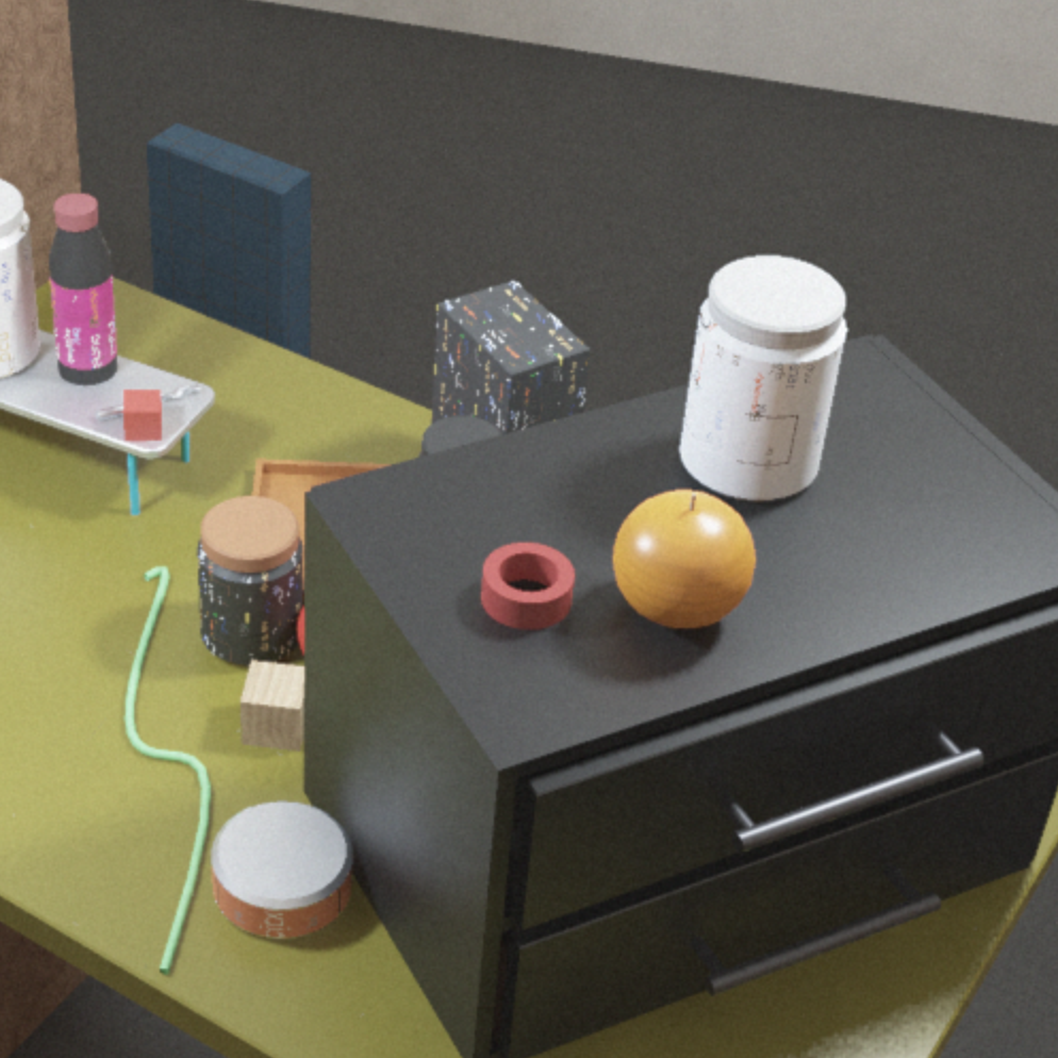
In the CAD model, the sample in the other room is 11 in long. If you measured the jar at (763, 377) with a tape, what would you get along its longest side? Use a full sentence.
The span of the jar at (763, 377) along its longest direction is 5.3 in.
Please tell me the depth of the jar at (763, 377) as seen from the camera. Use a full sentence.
The camera depth at the jar at (763, 377) is 45.5 in.
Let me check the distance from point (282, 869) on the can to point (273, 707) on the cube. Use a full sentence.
Between point (282, 869) on the can and point (273, 707) on the cube, the distance is 5.3 in.
